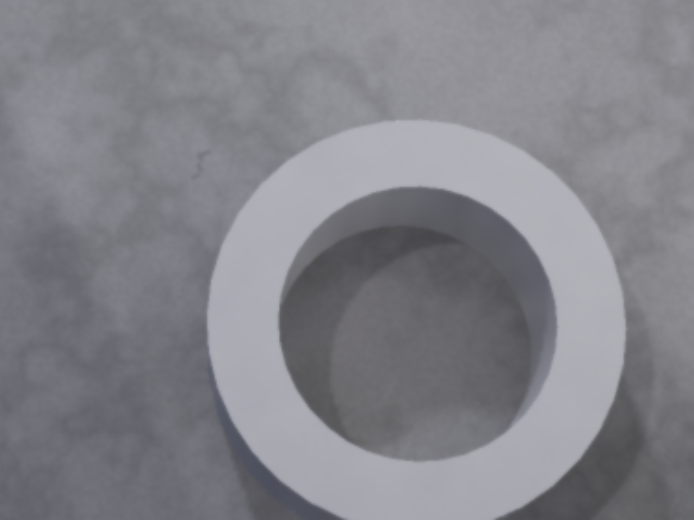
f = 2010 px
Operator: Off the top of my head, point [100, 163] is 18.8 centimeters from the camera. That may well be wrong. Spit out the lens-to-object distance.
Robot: The depth at point [100, 163] is 25 centimeters.
